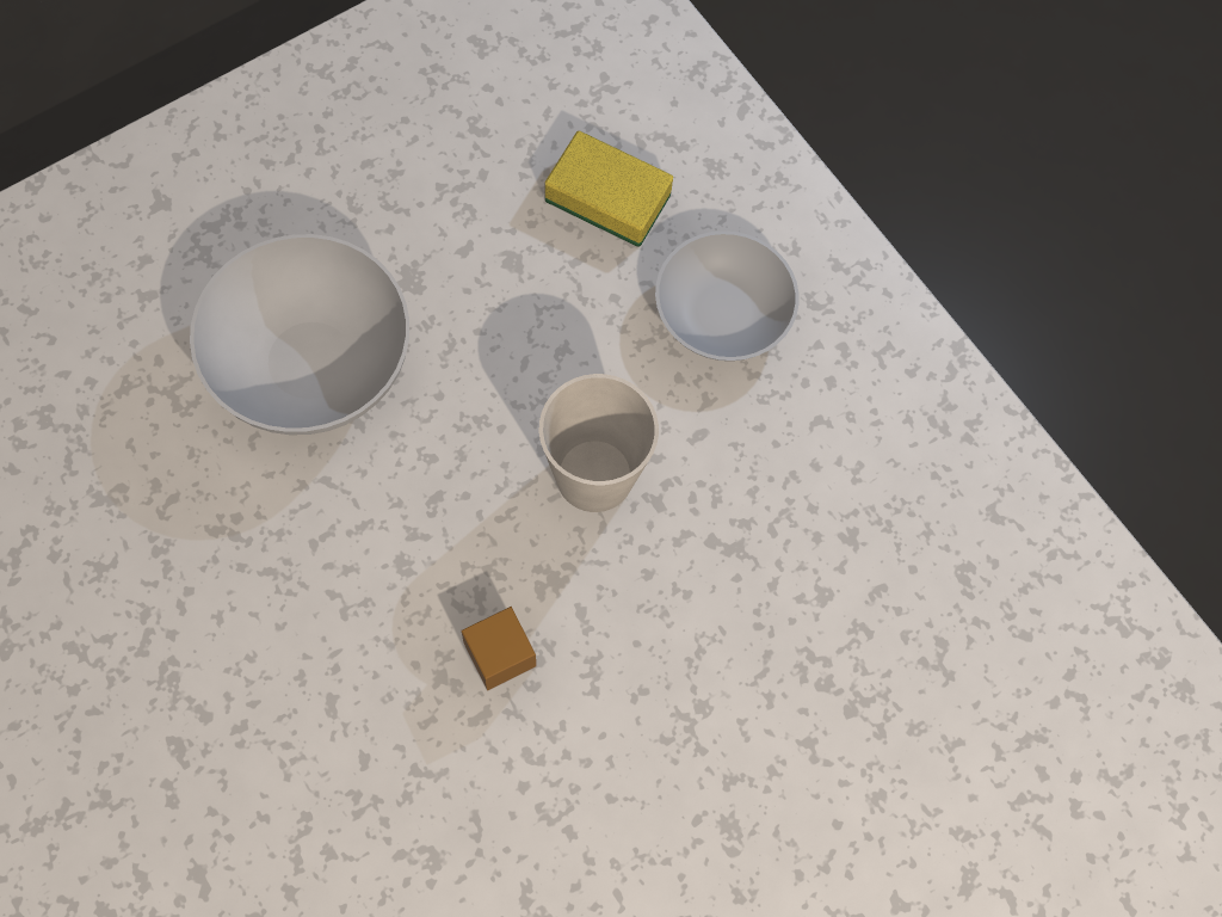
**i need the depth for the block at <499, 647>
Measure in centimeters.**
110.8 centimeters.

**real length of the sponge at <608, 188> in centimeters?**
Around 9.3 centimeters, longest side.

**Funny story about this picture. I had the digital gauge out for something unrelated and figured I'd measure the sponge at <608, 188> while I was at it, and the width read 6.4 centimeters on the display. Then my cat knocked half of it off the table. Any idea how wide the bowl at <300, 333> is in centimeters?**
16.3 centimeters

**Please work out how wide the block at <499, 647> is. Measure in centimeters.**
4.2 centimeters wide.

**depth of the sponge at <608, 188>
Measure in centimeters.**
124.5 centimeters.

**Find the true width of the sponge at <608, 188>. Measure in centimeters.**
From what you told me, 6.4 centimeters.

